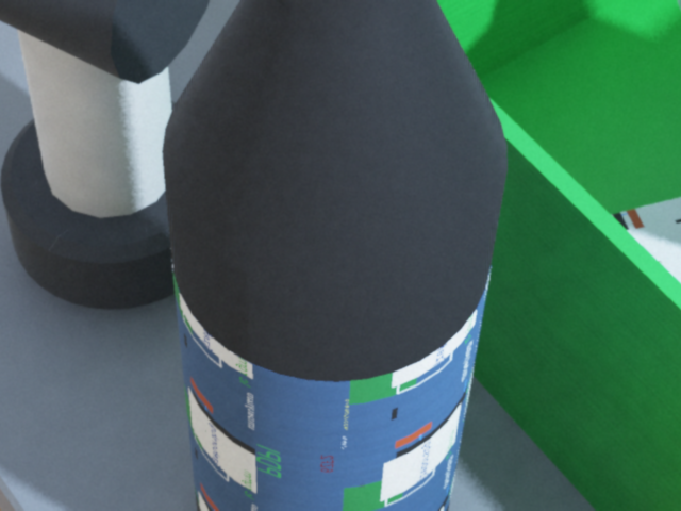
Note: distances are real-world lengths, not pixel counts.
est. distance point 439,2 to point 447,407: 202 millimetres
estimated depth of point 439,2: 564 millimetres
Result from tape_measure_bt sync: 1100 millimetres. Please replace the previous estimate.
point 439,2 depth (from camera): 1100 millimetres
